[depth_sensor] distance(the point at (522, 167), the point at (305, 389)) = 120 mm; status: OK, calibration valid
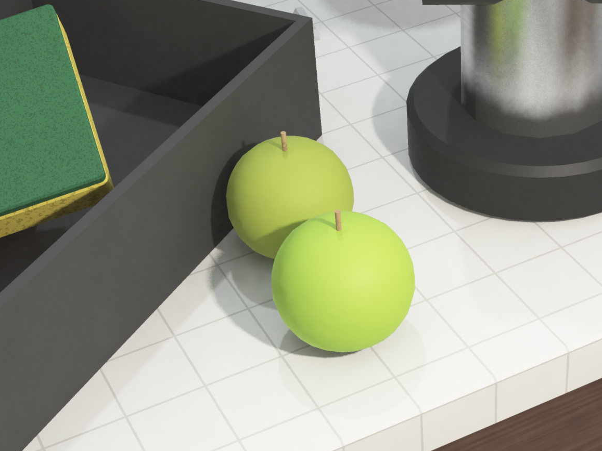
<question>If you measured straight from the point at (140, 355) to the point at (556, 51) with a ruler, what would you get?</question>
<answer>185 mm</answer>
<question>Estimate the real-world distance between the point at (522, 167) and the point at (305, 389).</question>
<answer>120 mm</answer>
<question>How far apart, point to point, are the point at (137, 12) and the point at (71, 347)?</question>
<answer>185 mm</answer>
